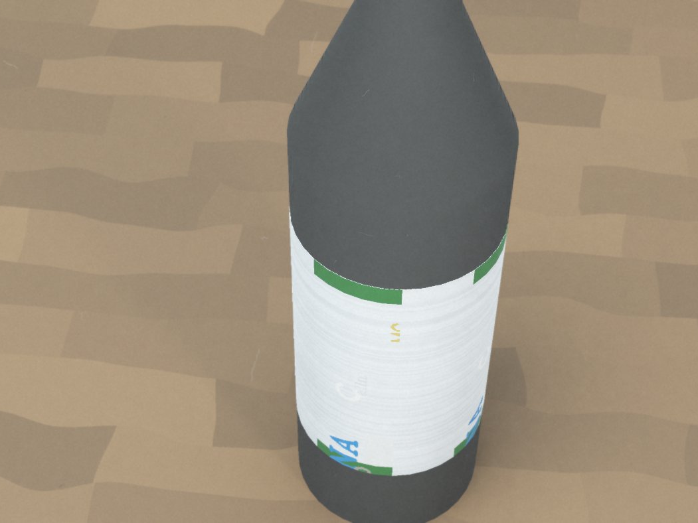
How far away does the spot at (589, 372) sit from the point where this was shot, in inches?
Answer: 24.1
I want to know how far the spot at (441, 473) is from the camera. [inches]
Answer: 21.1
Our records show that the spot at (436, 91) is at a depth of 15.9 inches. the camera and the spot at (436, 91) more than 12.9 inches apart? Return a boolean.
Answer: True
